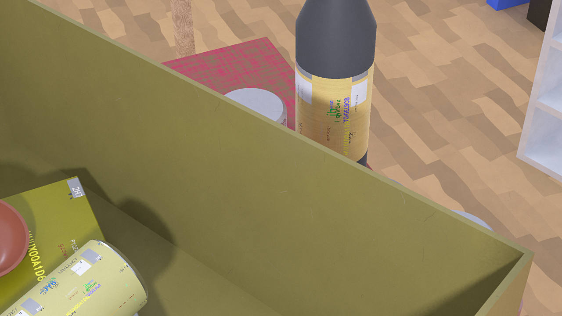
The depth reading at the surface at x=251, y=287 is 74cm.
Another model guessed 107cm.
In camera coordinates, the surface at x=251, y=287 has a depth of 74cm.
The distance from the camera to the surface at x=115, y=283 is 60cm.
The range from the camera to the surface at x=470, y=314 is 56cm.
